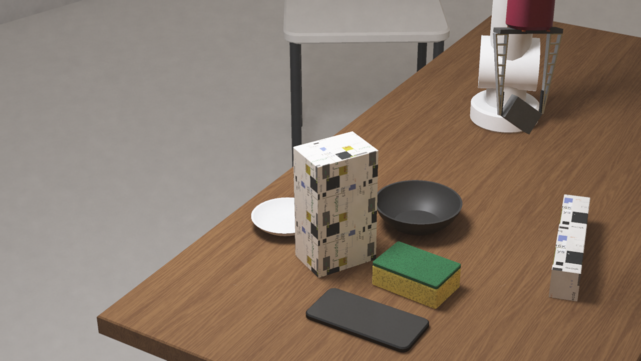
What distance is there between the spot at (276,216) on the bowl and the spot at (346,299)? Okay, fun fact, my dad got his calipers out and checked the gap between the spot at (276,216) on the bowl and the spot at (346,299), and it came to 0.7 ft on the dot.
0.7 ft
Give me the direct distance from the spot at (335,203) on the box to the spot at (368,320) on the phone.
0.5 ft
